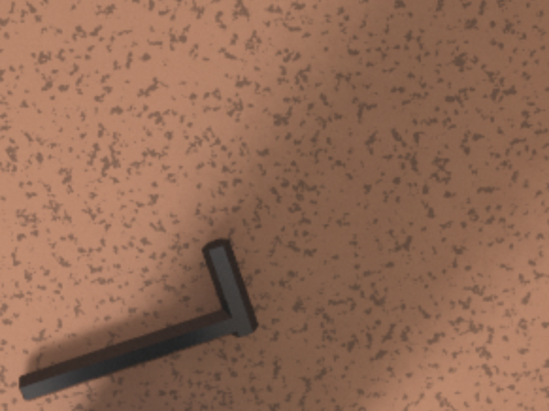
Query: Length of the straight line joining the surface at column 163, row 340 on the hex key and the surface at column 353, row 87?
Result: 7.8 cm
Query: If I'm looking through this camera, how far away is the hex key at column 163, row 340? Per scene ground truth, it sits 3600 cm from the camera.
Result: That 3600 cm doesn't fit this picture. I'd estimate 22.5 cm.
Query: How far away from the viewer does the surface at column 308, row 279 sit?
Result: 23.2 cm
